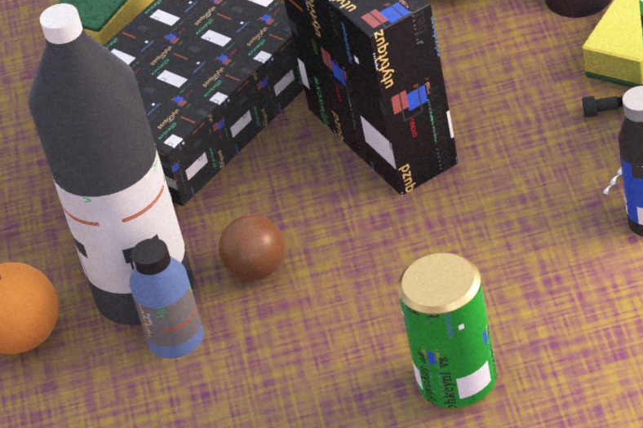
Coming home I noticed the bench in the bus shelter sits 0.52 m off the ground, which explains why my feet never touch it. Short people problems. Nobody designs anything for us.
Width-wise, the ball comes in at 0.06 m.
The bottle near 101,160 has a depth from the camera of 1.99 m.
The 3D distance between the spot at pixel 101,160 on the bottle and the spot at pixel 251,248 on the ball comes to 0.18 m.
